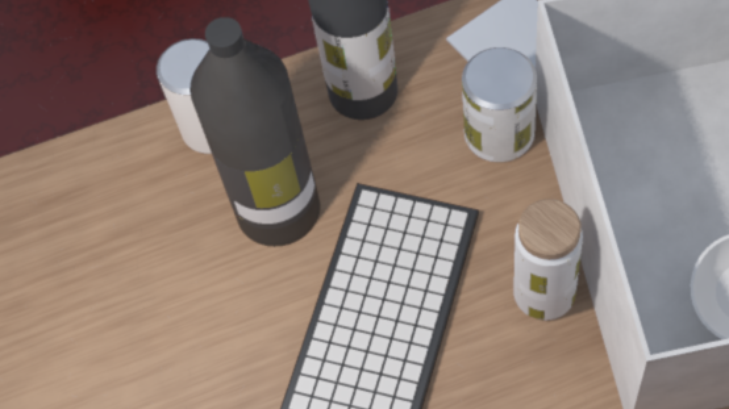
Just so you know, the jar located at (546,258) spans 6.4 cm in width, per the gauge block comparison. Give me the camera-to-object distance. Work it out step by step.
Real size ≈ 6.4 cm (your figure)
Edge pixels: (514, 255), (578, 262)
Size in the image = sqrt((578 - 514)^2 + (262 - 255)^2) = 64 px
Focal length ≈ 1330 px
Depth = focal length * real size / size in the image = 1330 * 6.4 / 64 = 133.0 cm
